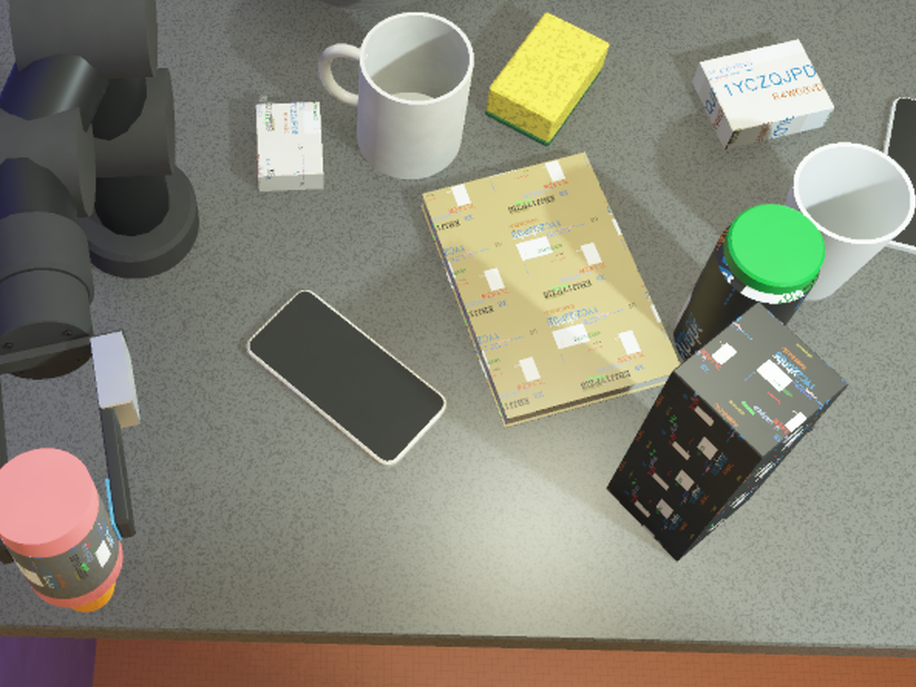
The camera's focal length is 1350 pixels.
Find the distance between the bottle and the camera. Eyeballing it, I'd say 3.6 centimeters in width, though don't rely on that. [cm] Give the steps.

Actual size: about 4.9 cm
Opposite edges: (11, 555), (103, 509)
Size in pixels = sqrt((103 - 11)^2 + (555 - 509)^2) = 103 px
Distance from the camera = focal length * actual size / size in pixels = 1350 * 4.9 / 103 = 64.2 cm
